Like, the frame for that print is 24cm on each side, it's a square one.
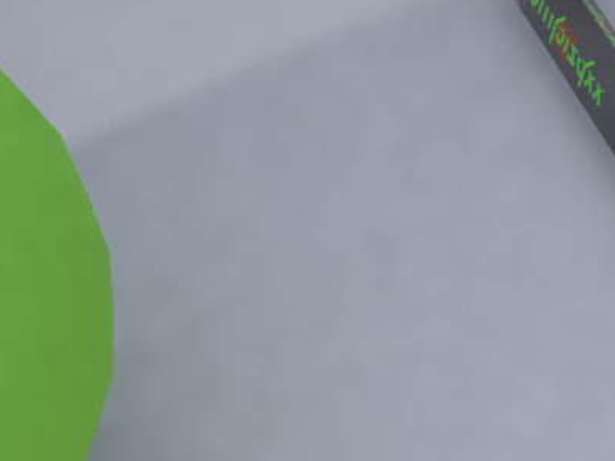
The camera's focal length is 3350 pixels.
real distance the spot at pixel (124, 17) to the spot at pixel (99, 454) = 7.3cm.
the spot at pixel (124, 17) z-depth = 42.1cm.
